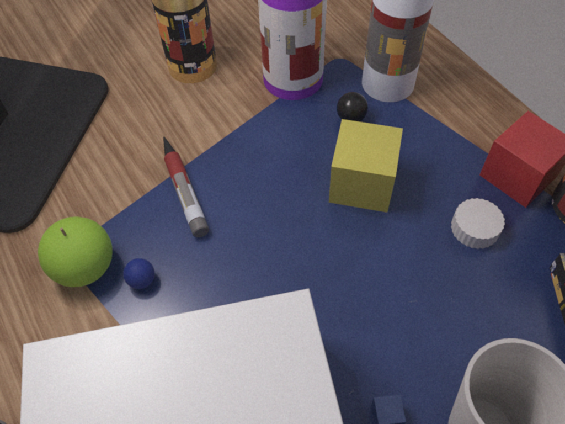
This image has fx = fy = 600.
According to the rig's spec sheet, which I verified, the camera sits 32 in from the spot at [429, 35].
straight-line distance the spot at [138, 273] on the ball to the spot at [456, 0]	81 in
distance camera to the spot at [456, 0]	89.5 in
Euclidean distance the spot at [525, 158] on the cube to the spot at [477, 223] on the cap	3.2 in
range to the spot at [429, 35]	32 in
